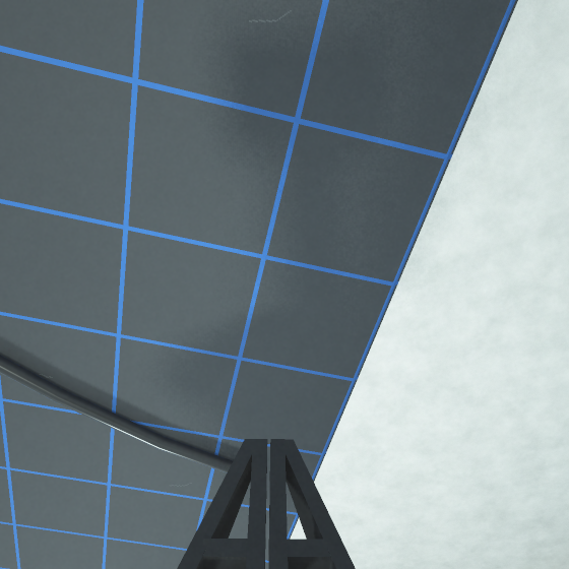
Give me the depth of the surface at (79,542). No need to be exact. About 26 cm from the camera.
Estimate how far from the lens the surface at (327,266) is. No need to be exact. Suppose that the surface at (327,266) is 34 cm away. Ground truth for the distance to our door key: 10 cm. 34 cm.
